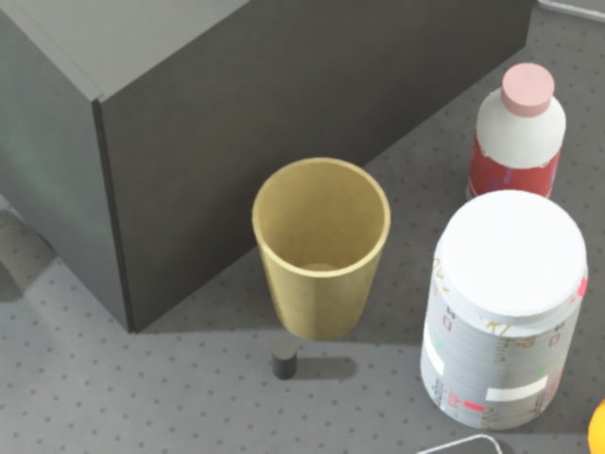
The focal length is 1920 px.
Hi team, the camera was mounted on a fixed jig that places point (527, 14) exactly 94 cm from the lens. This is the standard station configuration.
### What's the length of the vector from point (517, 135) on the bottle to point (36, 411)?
The segment joining point (517, 135) on the bottle and point (36, 411) has a length of 24.9 cm.

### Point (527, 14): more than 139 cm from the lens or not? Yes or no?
no

